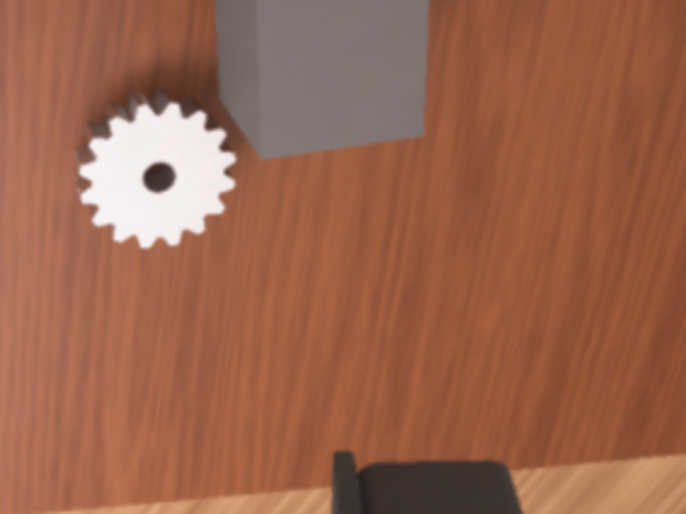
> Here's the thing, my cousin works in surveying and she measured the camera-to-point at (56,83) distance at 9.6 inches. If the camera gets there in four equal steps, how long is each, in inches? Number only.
2.4
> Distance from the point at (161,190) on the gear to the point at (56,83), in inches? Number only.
1.4
